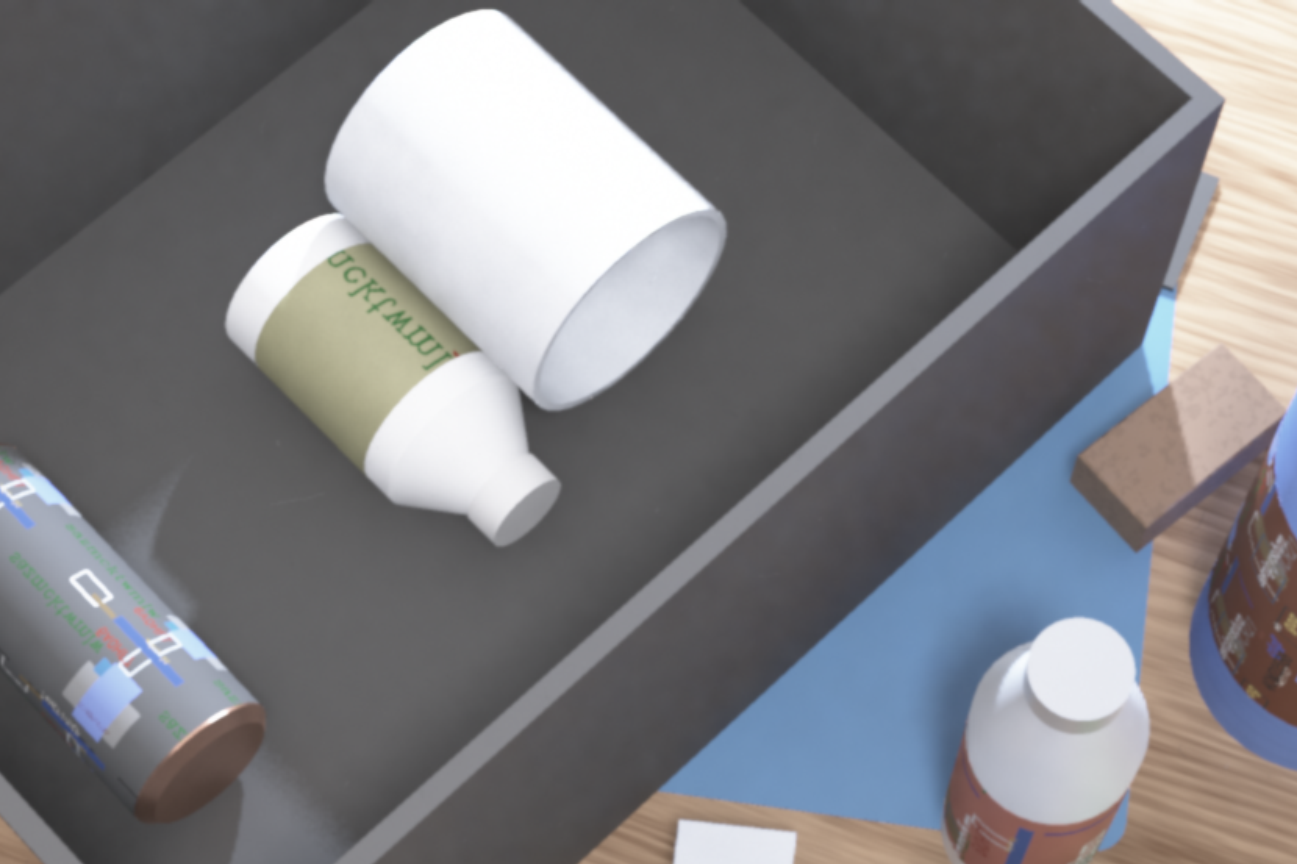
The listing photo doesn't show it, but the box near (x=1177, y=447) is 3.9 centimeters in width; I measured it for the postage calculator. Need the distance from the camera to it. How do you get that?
Actual span = 3.9 cm (as stated)
Opposite edges: (1144, 404), (1213, 490)
Span in the image = √((1213 - 1144)² + (490 - 404)²) = 110 px
Focal length ≈ 2750 px
Distance from the camera = focal length · actual span / span in the image = 2750 · 3.9 / 110 = 97.5 cm
